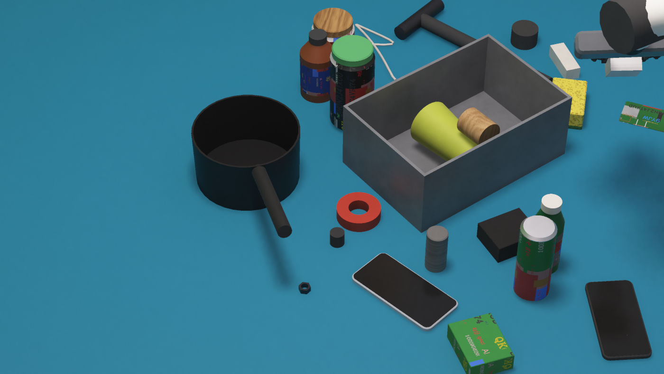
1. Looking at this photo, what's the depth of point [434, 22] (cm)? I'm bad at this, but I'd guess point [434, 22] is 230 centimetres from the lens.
279
